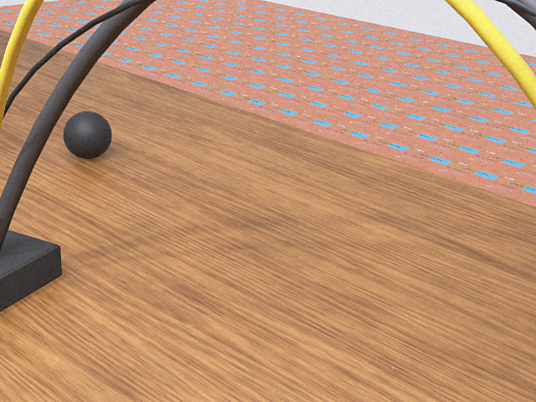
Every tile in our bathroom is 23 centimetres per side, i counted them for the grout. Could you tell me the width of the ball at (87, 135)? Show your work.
Depth ≈ 88.4 cm
Endpoints: (65, 124), (108, 145)
Span in pixels = sqrt((108 - 65)^2 + (145 - 124)^2) = 48 px
Focal length ≈ 850 px
Physical span = depth * span in pixels / focal length = 88.4 * 48 / 850 = 5.0 cm
